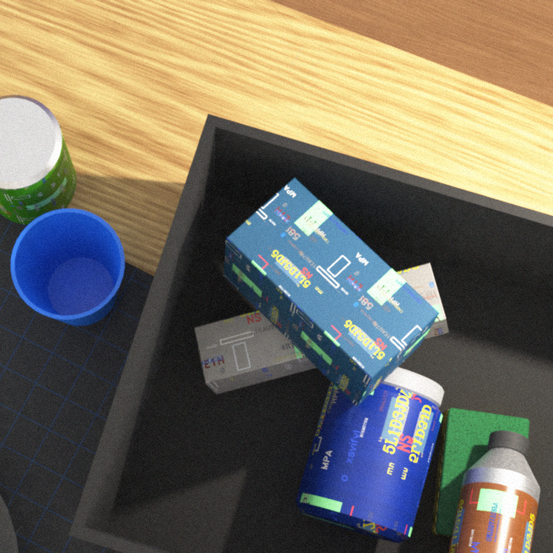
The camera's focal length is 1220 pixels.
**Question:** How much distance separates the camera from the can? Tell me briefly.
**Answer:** The camera is 35.5 inches from the can.

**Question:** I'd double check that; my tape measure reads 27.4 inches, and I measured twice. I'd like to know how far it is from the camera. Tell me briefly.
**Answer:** The depth is 27.4 inches.

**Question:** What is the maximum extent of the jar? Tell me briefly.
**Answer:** 3.7 inches.

